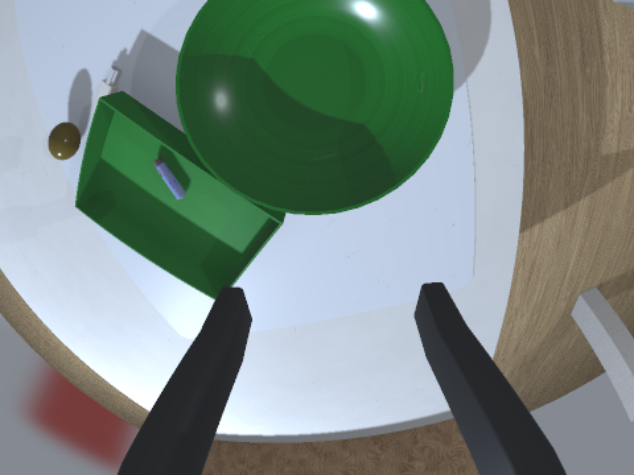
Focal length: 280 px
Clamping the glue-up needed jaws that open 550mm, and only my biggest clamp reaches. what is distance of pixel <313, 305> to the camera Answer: 337mm
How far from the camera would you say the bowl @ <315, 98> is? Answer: 201mm
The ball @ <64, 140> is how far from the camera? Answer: 186mm
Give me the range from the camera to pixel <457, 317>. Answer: 79mm
